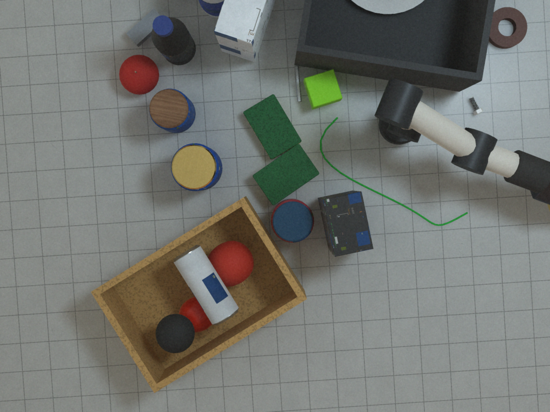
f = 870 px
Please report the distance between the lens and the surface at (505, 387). 1.57 meters
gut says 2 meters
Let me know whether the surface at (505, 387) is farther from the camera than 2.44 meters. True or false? False
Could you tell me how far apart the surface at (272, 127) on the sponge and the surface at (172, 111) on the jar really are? 0.19 meters
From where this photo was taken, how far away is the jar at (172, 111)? 1.44 meters
